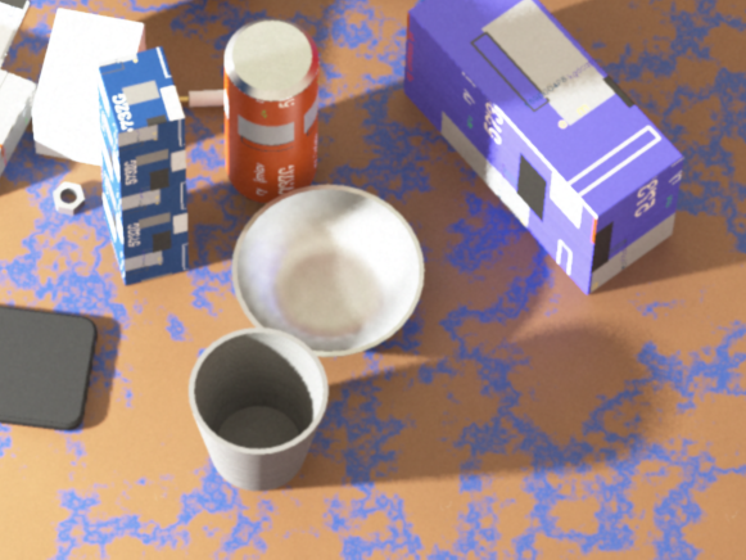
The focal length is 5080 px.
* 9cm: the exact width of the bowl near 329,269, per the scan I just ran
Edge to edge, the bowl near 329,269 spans 9cm.
